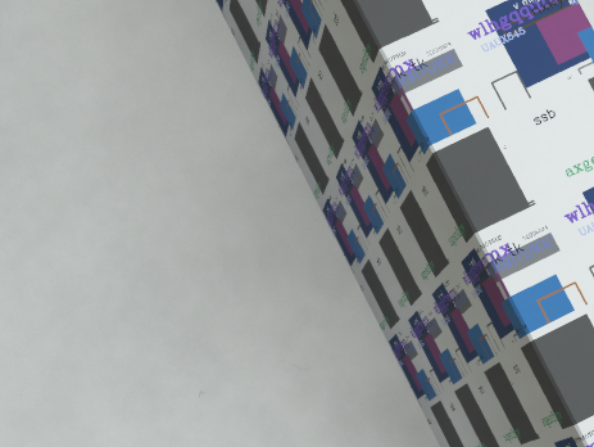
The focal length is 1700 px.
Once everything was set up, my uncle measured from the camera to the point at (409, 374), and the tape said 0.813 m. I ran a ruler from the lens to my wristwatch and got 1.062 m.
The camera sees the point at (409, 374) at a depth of 0.813 m.
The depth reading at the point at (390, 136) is 0.632 m.
